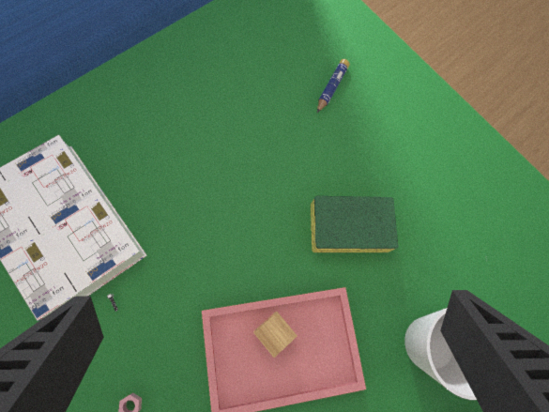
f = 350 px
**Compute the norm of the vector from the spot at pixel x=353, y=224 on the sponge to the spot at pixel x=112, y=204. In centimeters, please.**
29 cm

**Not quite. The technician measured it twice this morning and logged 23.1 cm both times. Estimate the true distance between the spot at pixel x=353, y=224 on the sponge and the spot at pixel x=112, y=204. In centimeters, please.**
23.1 cm

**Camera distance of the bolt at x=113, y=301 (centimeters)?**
31.4 cm

